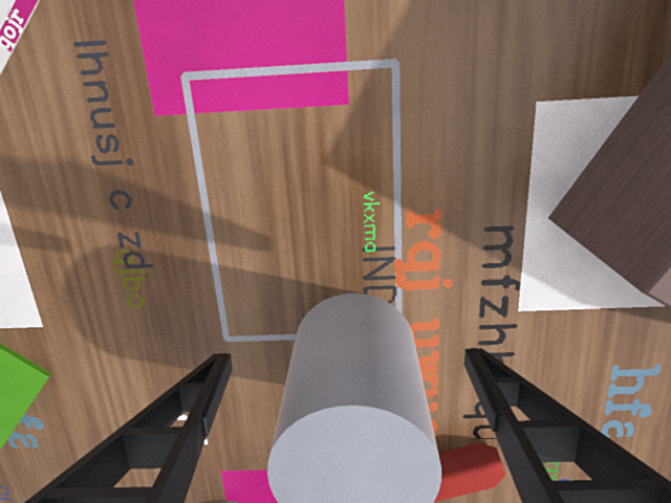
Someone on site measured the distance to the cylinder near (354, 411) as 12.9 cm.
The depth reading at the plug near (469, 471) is 20.4 cm.
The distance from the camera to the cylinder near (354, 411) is 12.9 cm.
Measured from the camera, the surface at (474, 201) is 17.7 cm away.
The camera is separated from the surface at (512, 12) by 15.4 cm.
